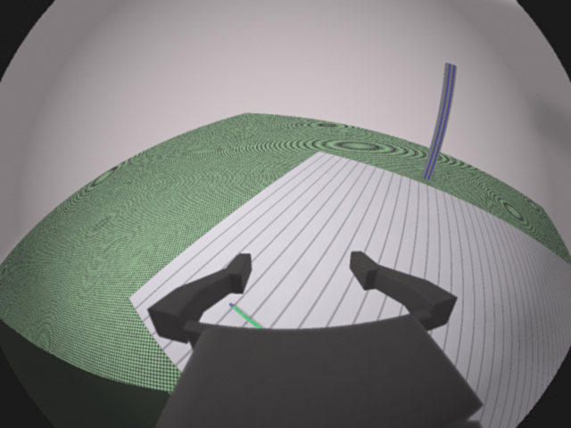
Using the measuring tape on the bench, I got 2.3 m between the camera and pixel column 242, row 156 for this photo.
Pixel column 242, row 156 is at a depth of 2.3 m.
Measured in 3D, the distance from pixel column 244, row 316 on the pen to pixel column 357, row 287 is 0.221 m.
